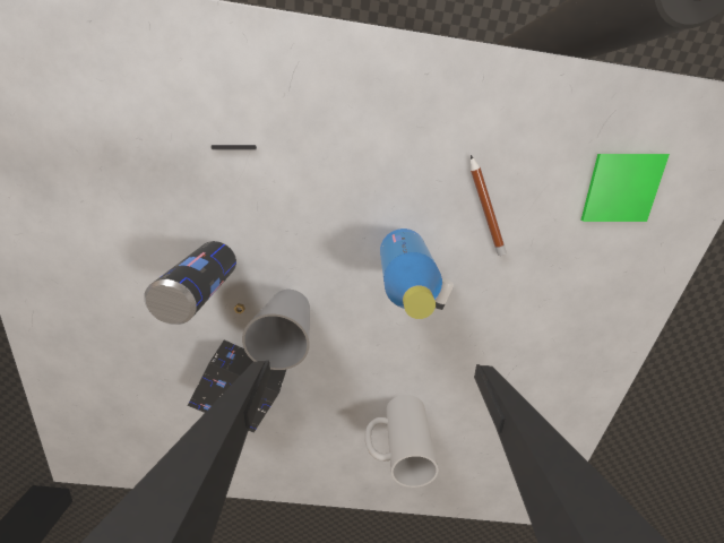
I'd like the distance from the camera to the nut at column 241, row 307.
50 centimetres.

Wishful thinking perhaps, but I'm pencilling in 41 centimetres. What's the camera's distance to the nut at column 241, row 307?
50 centimetres.

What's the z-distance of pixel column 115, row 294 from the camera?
50 centimetres.

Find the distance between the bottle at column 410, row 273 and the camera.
34.9 centimetres.

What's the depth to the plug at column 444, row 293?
47.7 centimetres.

